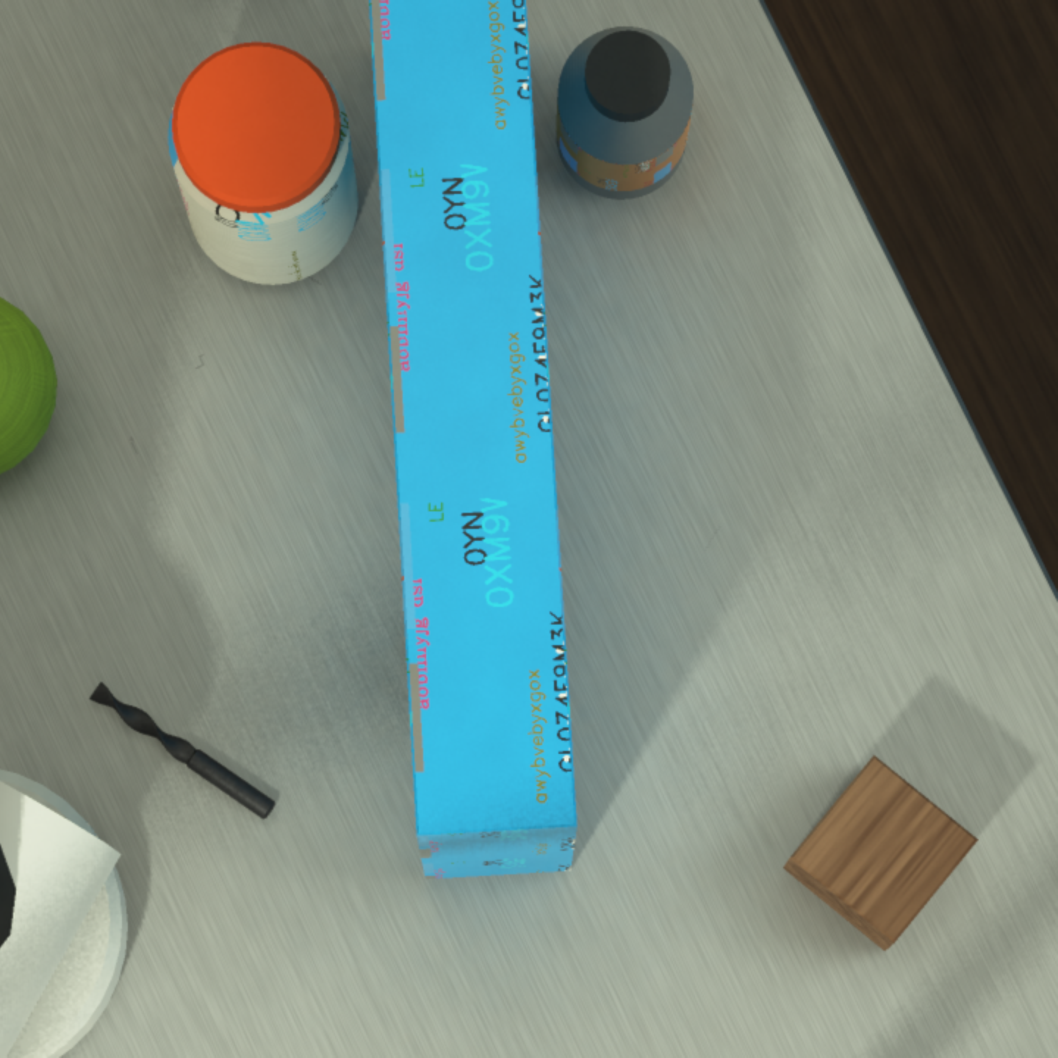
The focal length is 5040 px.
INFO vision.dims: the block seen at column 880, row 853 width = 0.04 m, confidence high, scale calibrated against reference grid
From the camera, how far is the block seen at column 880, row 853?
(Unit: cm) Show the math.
Real span = 4.0 cm (from the question)
Edge pixels: (829, 811), (931, 895)
Span in the image = sqrt((931 - 829)^2 + (895 - 811)^2) = 132 px
Depth = focal length * real span / span in the image = 5040 * 4.0 / 132 = 152.7 cm
